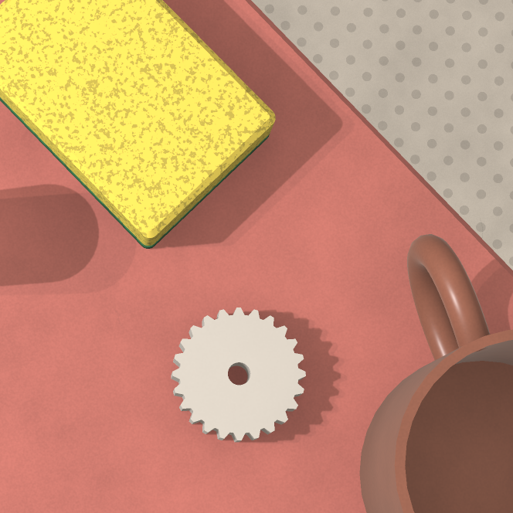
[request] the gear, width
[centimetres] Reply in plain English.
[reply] Just about 3.9 cm.
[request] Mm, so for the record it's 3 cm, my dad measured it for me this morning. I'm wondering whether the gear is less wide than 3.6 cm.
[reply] Yes.
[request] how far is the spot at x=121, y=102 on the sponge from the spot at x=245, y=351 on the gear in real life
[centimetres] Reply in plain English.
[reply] It comes to 6.9 cm.
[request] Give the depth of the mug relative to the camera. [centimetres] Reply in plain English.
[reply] 48.5 cm.
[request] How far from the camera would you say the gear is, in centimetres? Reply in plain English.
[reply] 48.1 cm from the camera.
